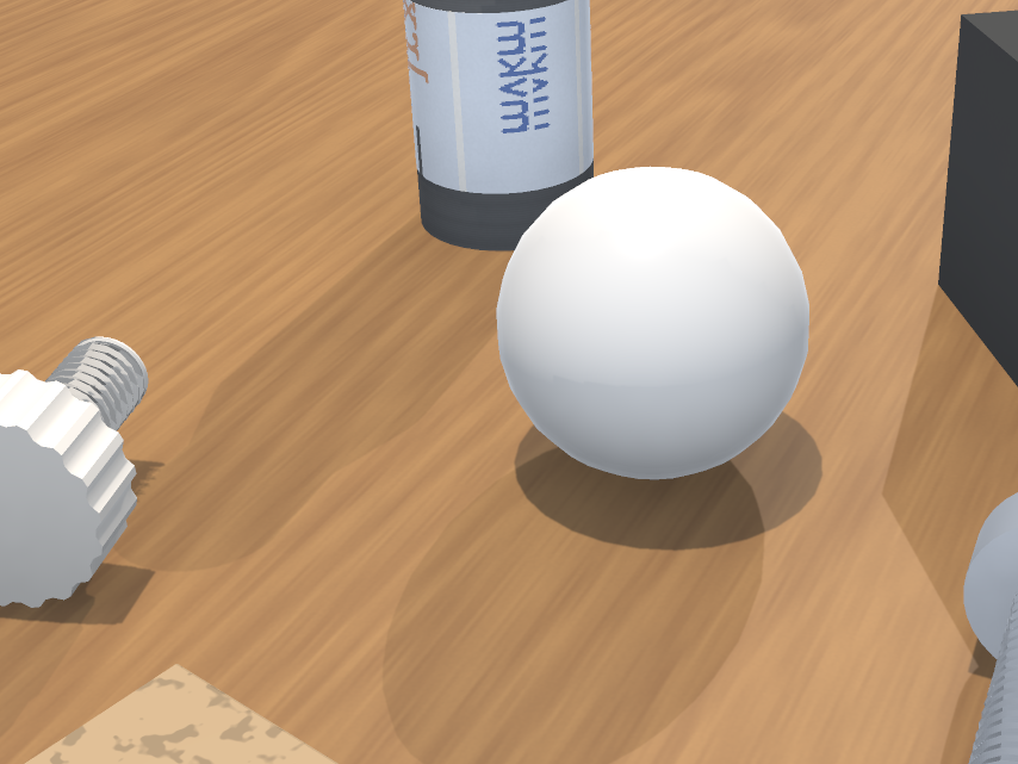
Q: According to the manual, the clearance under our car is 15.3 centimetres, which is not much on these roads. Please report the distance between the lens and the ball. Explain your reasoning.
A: Actual size: about 5.4 cm
Endpoints: (497, 323), (808, 323)
Apparent size = 808 - 497 = 311 px
Focal length: about 1620 px
Distance from the camera = focal length * actual size / apparent size = 1620 * 5.4 / 311 = 28.1 cm
